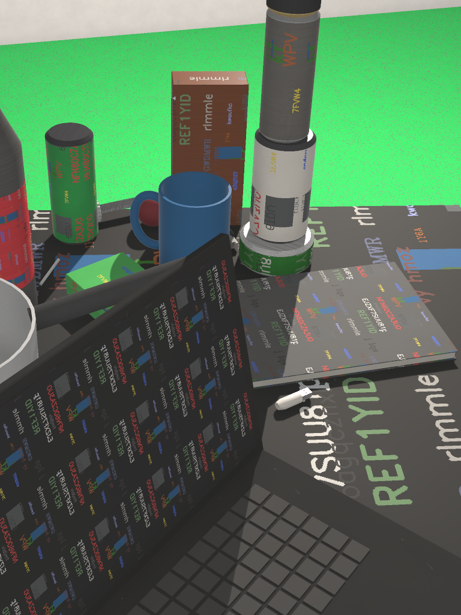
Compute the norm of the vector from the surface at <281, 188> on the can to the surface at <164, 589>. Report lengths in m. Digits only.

0.465

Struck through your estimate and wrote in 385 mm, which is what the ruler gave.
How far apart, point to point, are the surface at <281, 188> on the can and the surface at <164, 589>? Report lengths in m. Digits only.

0.385

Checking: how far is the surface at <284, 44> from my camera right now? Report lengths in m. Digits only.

0.756

